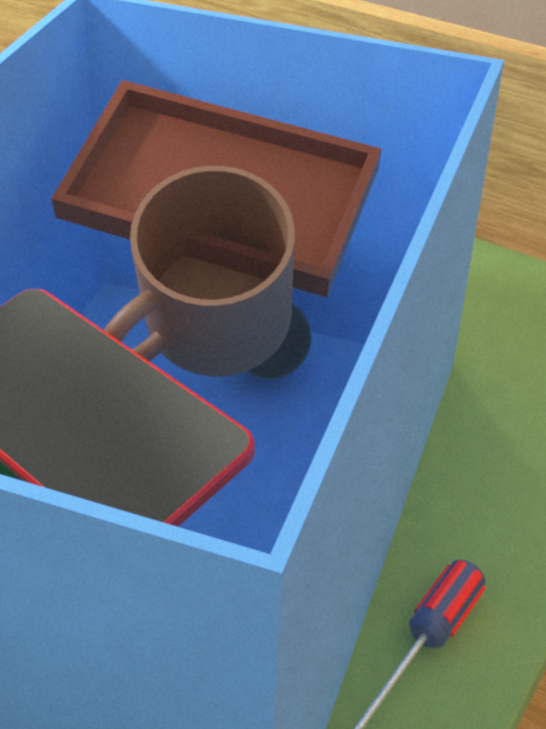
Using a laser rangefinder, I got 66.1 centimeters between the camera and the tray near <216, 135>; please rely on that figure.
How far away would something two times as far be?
132.2 centimeters
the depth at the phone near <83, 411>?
49.5 centimeters
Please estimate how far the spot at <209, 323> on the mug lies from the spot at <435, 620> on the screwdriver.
19.3 centimeters
